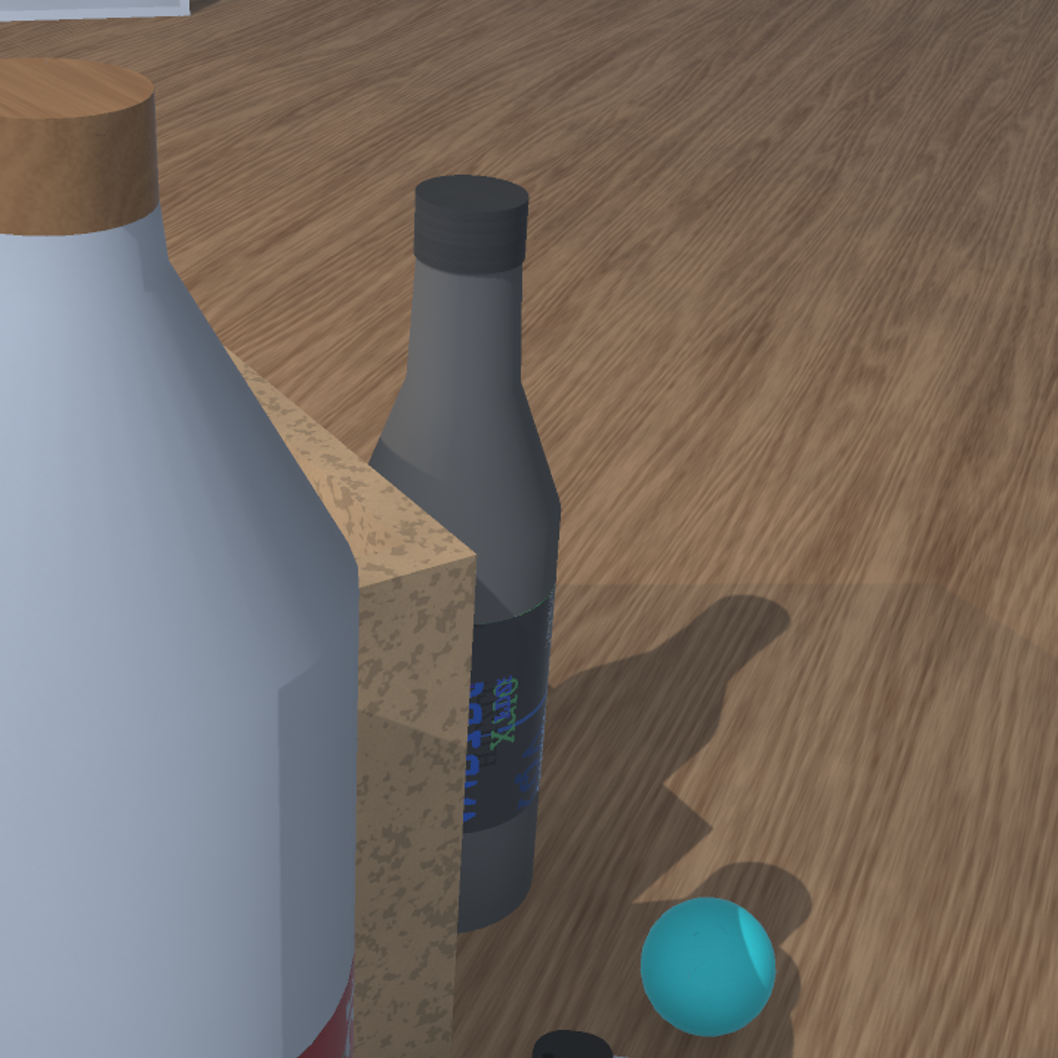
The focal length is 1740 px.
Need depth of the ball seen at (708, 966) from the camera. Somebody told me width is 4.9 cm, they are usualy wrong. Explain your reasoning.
Physical size ≈ 3.8 cm
Edge pixels: (641, 966), (774, 966)
Apparent size = 774 - 641 = 133 px
Depth = focal length * physical size / apparent size = 1740 * 3.8 / 133 = 49.7 cm
